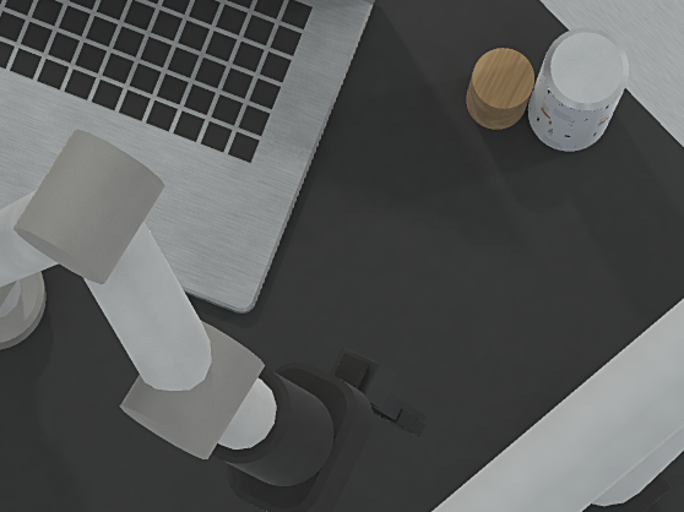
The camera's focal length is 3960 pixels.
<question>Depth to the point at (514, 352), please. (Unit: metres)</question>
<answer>around 2.56 m</answer>
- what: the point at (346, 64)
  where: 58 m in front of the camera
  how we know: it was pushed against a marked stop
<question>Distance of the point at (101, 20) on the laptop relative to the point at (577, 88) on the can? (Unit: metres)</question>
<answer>around 0.33 m</answer>
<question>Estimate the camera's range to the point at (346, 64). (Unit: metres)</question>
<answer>That 58 m doesn't fit this picture. I'd estimate 2.58 m.</answer>
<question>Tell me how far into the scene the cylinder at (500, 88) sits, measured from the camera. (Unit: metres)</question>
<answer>around 2.52 m</answer>
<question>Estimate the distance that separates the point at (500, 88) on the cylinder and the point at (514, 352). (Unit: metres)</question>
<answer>around 0.17 m</answer>
